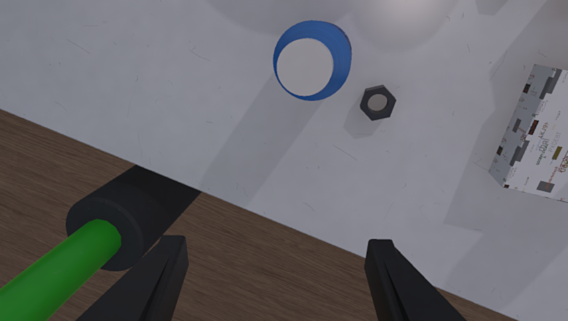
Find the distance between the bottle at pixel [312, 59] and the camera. 200 mm
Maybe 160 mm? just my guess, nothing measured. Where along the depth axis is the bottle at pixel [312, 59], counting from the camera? 200 mm
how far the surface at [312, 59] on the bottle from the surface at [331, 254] 1146 mm
